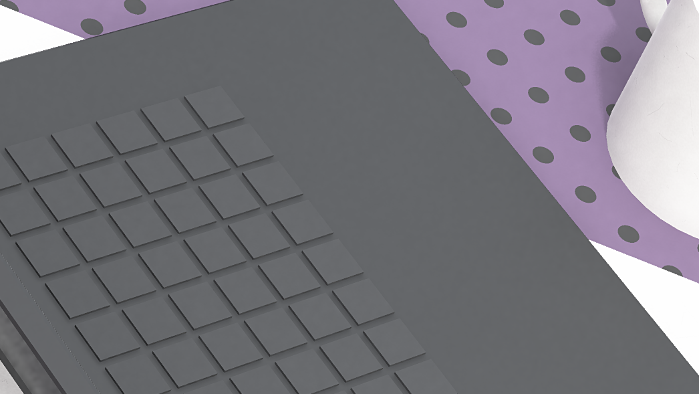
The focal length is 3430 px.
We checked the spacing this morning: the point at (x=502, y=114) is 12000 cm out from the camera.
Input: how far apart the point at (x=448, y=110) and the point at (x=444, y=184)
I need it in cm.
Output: 3.8 cm.
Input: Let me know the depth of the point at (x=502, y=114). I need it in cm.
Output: I think there's been a mix-up: it looks like 127.9 cm, not 12000 cm.
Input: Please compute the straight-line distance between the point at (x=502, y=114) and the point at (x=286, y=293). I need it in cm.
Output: 15.3 cm.
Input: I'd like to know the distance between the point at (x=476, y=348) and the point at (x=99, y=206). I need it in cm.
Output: 13.7 cm.
